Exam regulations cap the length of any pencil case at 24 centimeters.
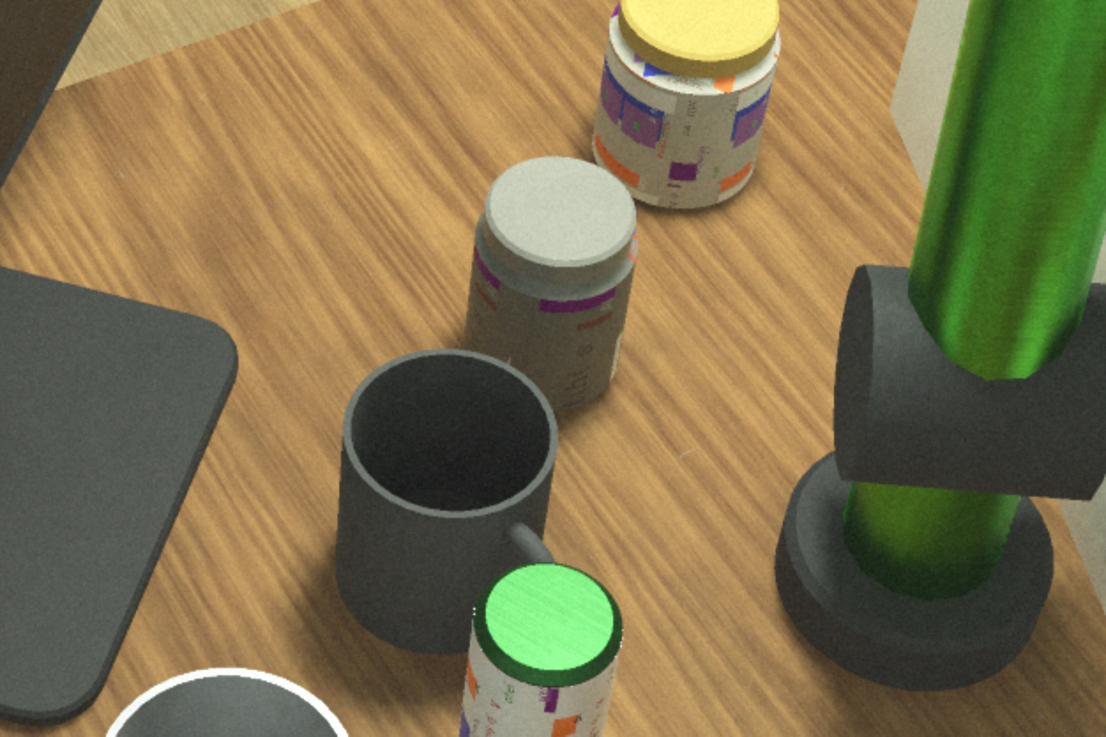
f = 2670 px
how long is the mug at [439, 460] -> 12.5 centimeters
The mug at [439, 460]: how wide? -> 8.2 centimeters
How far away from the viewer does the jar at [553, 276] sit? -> 110.5 centimeters
